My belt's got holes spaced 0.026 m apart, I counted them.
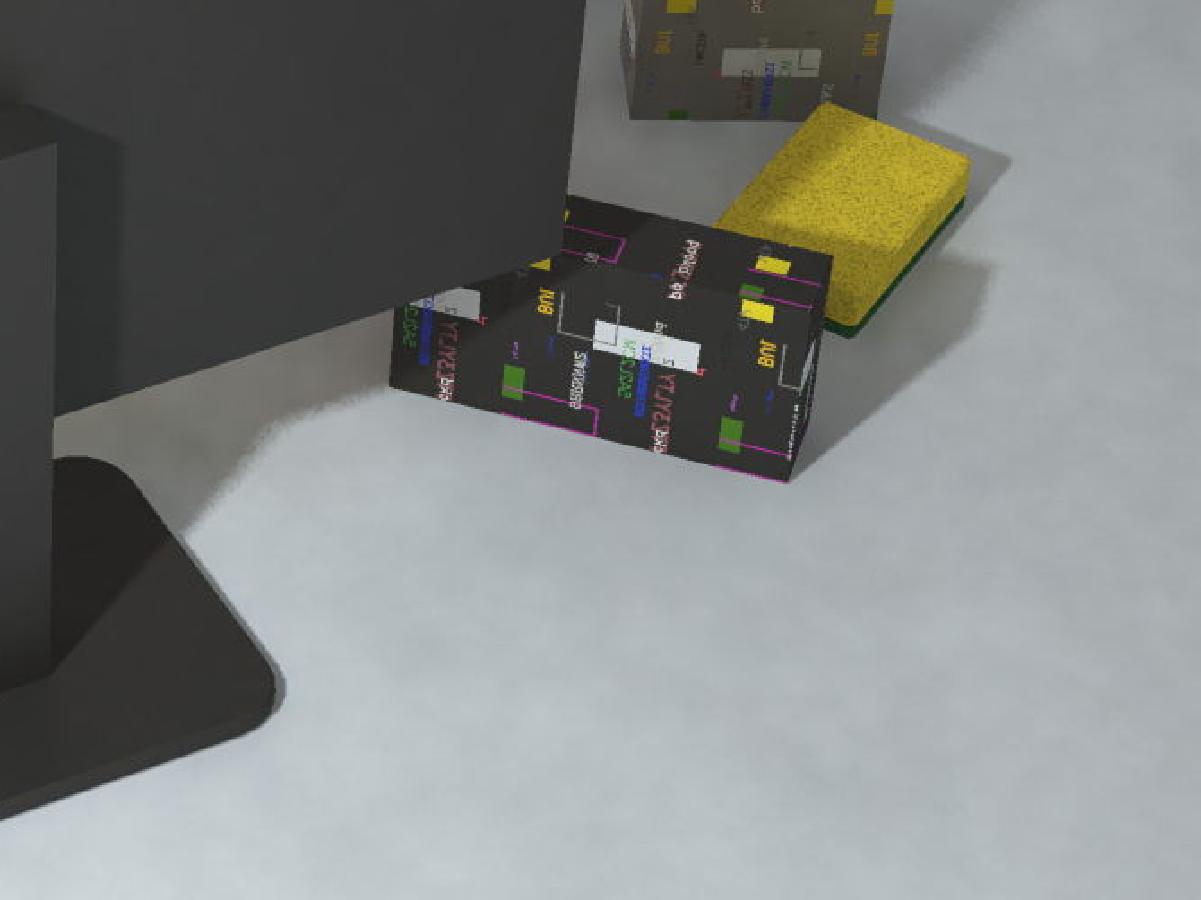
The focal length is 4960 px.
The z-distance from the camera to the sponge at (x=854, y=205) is 2.16 m.
